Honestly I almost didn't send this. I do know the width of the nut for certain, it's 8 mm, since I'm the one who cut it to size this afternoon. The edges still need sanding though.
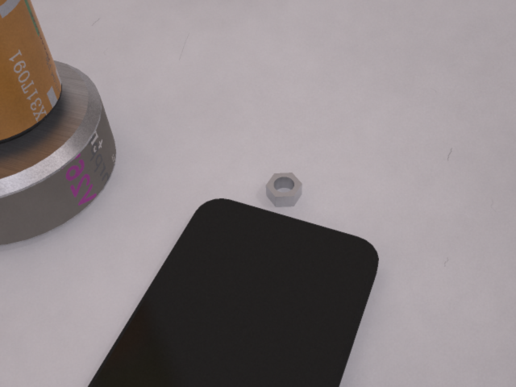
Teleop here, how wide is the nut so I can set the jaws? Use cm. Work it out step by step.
Real size ≈ 0.8 cm (your figure)
So the width is 0.8 cm.
